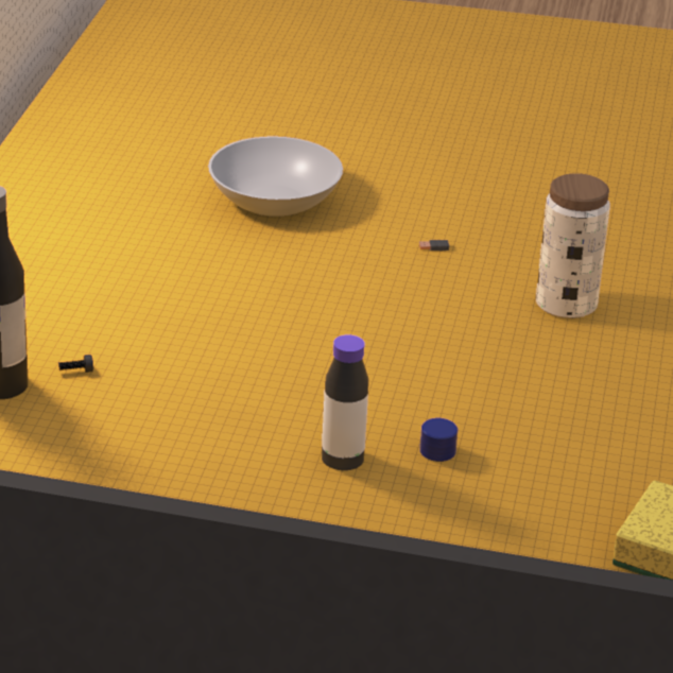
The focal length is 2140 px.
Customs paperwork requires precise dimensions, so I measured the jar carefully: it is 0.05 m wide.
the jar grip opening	0.05 m.
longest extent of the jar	0.12 m.
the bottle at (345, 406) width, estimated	0.03 m.
